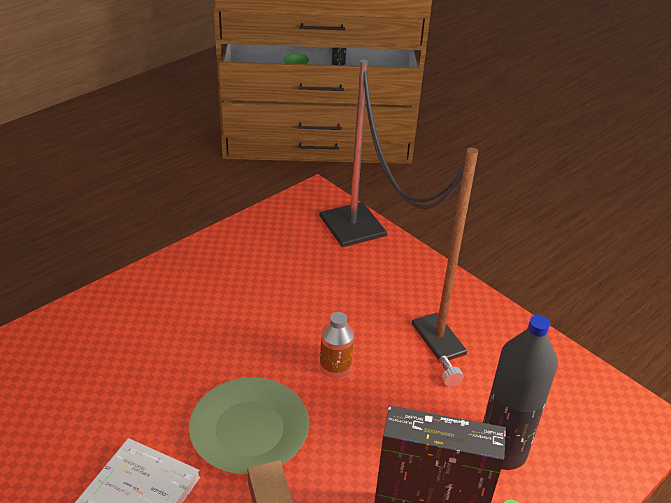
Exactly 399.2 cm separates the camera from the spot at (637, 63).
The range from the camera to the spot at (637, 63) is 399.2 cm.
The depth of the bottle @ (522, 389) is 119.5 cm.
